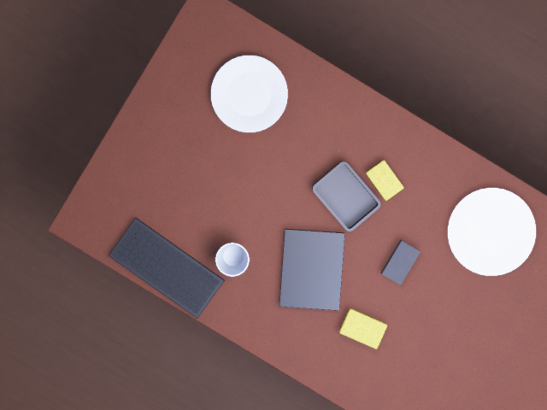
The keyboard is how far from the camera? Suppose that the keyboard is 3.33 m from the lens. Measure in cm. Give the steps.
Distance: about 333.0 cm (as stated)
So the depth is 333.0 cm.
